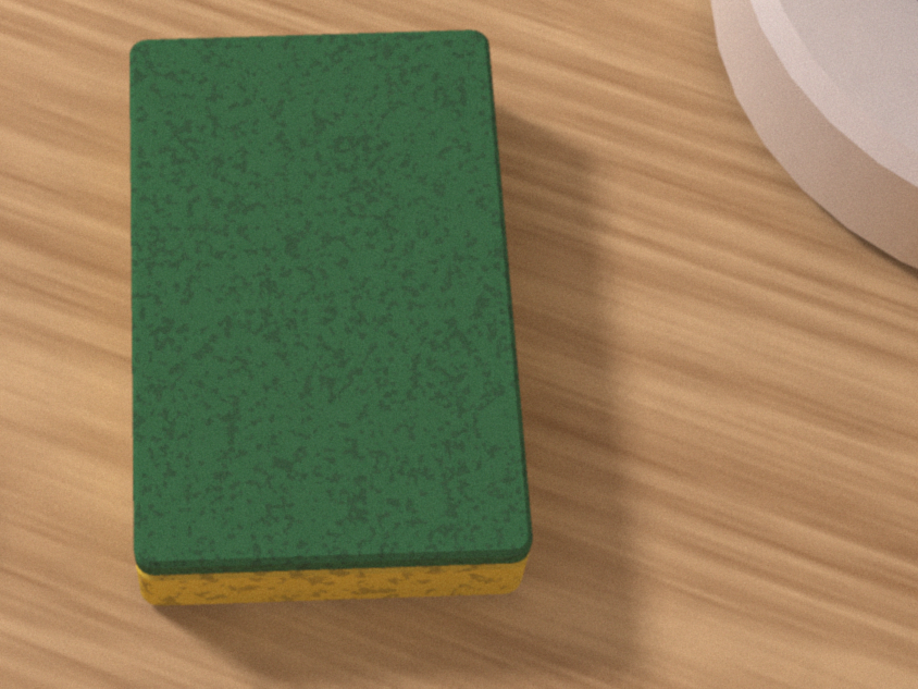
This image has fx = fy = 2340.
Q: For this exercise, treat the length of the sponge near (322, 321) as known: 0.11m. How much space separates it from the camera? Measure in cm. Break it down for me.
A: Physical size = 11.0 cm (your figure)
Opposite edges: (315, 34), (335, 599)
Size in the image = √((335 − 315)² + (599 − 34)²) = 565 px
Distance from the camera = focal length × physical size ÷ size in the image = 2340 × 11.0 ÷ 565 = 45.6 cm
